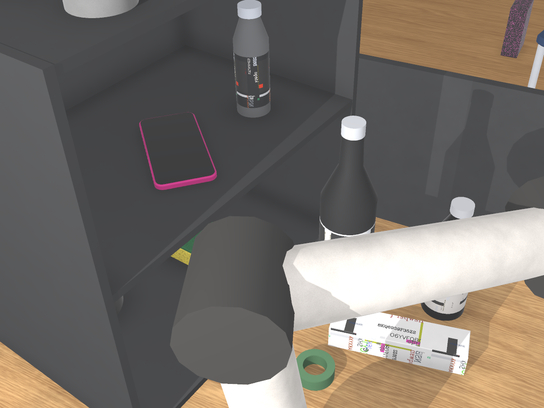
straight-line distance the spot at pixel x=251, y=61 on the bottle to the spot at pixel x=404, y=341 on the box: 41.7cm
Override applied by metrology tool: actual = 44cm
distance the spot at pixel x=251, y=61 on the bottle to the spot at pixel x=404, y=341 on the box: 44cm
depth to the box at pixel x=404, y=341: 91.6cm
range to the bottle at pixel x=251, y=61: 88.8cm
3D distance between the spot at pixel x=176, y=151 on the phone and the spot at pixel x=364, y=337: 37cm
